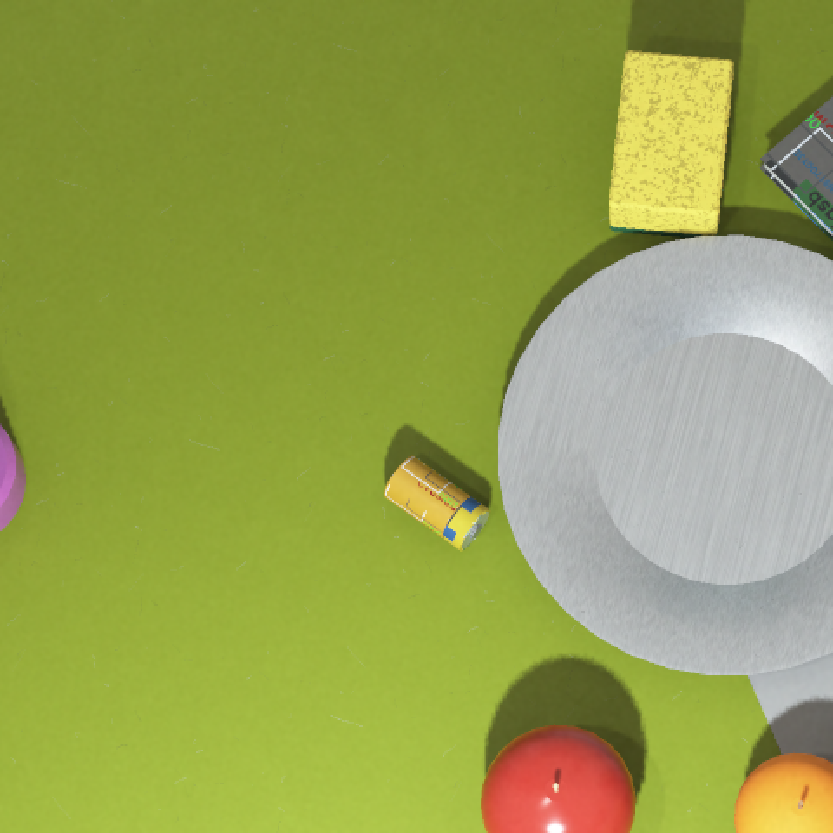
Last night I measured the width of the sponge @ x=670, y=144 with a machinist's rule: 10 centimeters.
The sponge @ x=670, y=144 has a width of 10 centimeters.
